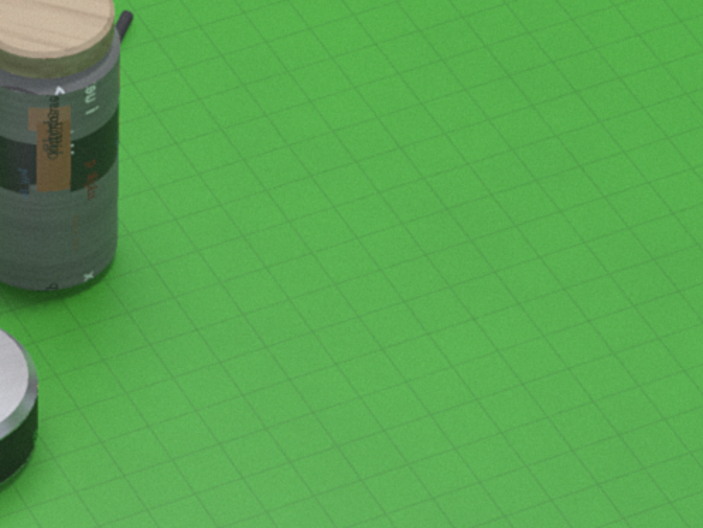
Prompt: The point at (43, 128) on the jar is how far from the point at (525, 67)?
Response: 0.9 feet.

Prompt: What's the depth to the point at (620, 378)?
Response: 8.7 feet.

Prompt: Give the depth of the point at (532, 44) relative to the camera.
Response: 9.2 feet.

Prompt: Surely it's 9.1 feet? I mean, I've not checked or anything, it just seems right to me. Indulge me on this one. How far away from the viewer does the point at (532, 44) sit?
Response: 9.2 feet.

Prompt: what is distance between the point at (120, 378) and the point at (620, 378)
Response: 0.7 feet.

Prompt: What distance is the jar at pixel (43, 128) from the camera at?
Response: 8.5 feet.

